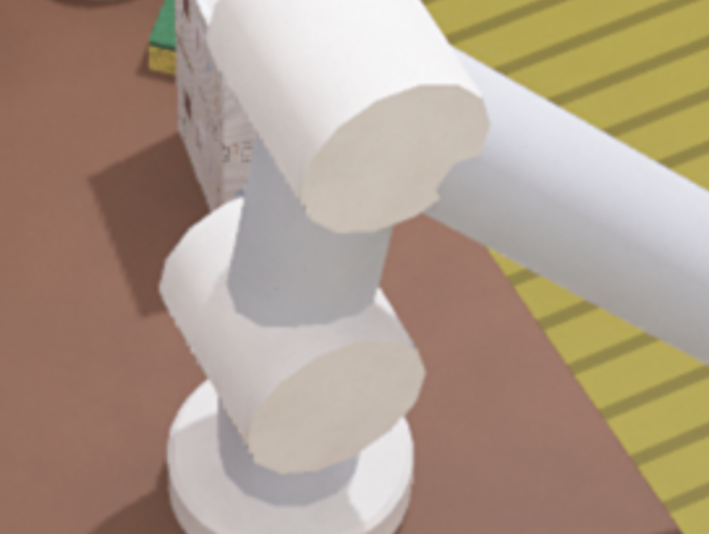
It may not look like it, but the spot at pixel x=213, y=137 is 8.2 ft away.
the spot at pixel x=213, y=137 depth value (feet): 8.2
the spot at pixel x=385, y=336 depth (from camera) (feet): 7.4
